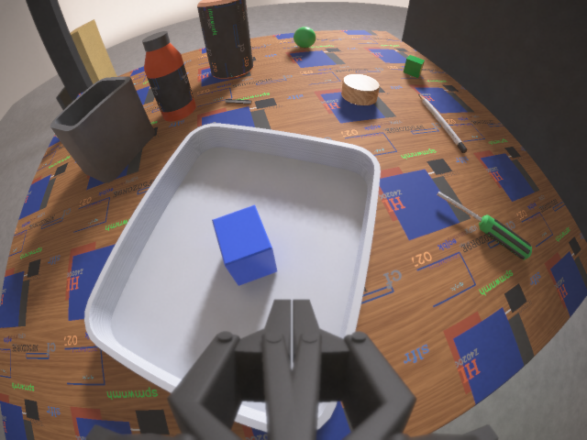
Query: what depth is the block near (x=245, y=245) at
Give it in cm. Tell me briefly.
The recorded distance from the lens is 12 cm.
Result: 12 cm from the camera.
